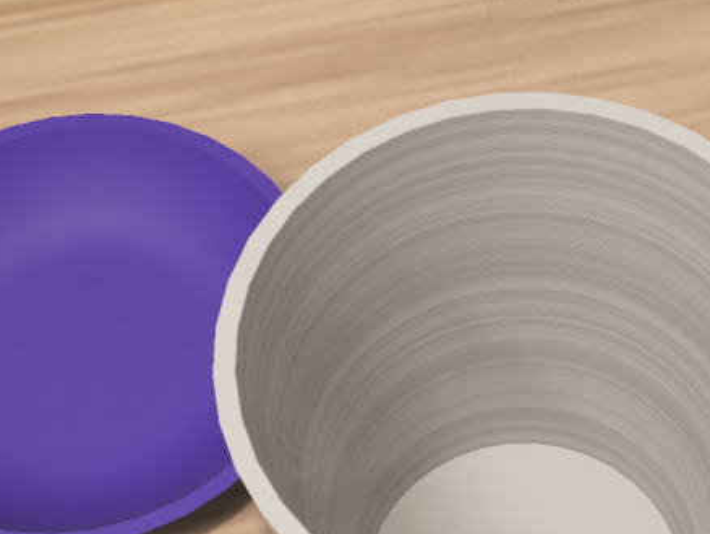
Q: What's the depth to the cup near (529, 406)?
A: Approx. 35.2 cm
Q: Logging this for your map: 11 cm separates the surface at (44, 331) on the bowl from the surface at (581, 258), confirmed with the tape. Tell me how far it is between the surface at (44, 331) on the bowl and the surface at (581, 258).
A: 11 cm
